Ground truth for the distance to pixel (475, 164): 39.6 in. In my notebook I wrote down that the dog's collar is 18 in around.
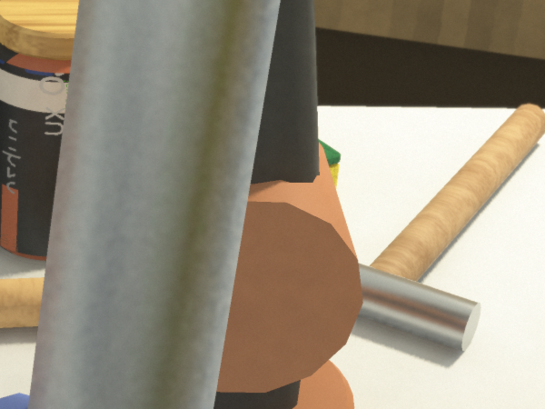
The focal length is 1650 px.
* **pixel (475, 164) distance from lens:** 39.6 in
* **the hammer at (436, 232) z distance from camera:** 36.6 in
